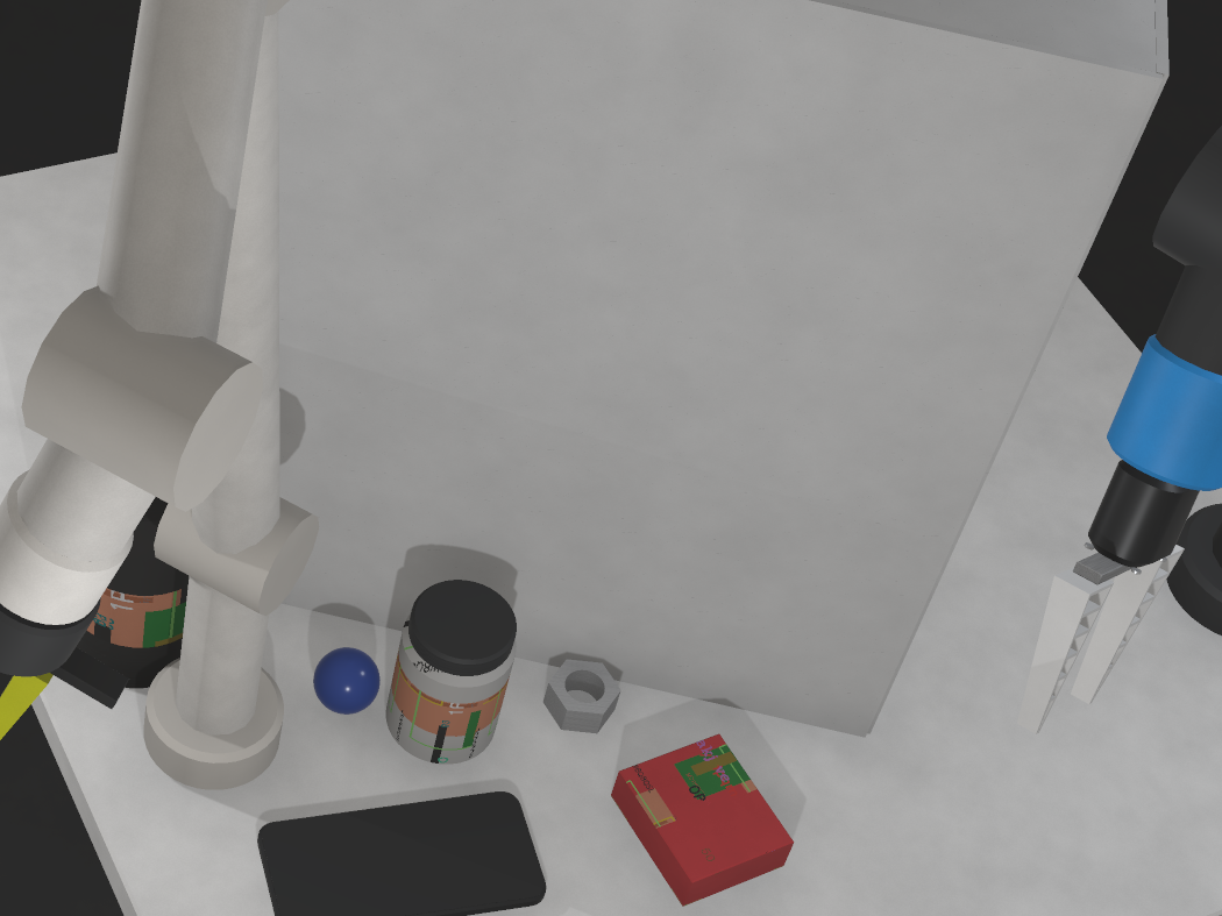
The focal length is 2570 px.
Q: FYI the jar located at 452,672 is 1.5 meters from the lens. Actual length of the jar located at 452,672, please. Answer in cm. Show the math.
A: Distance = 150.0 cm (your figure)
Opposite edges: (429, 761), (474, 582)
Size in the image = sqrt((474 - 429)**2 + (761 - 582)**2) = 185 px
Actual size = distance * size in the image / focal length = 150.0 * 185 / 2570 = 10.8 cm
